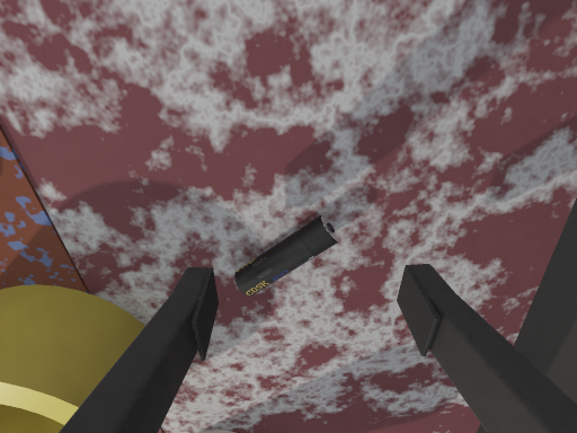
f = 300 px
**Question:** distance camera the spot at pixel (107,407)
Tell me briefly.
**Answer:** Maybe 68 mm.

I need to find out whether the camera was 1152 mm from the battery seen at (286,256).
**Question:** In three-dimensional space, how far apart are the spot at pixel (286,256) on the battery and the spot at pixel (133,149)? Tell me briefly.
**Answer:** It's about 76 mm.

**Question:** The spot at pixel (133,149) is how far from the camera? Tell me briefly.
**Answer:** Depth: 118 mm.

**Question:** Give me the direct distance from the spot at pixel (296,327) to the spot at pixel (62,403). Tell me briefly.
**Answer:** Estimated: 109 mm.

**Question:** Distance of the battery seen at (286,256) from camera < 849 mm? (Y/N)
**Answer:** Y

